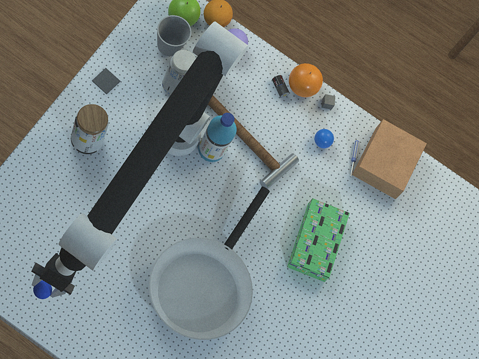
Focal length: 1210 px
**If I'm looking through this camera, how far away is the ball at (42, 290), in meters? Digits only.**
2.54

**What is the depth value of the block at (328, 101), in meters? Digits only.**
2.99

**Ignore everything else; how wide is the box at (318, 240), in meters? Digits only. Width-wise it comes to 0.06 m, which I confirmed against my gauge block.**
0.06

